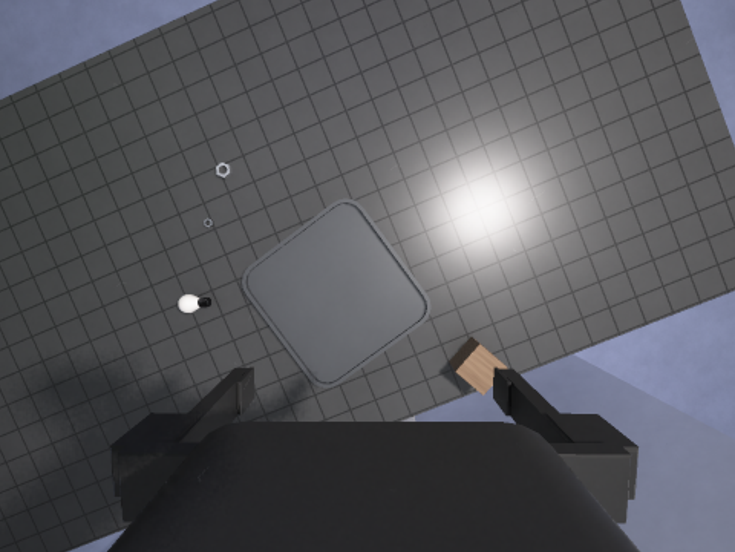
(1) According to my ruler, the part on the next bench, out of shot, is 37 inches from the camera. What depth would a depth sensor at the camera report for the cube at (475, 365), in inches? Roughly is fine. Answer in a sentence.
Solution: The camera sees the cube at (475, 365) at a depth of 17 inches.
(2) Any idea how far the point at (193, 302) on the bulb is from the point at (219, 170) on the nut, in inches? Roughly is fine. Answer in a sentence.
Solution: Taking depth into account, the point at (193, 302) on the bulb and the point at (219, 170) on the nut are 6 inches apart.
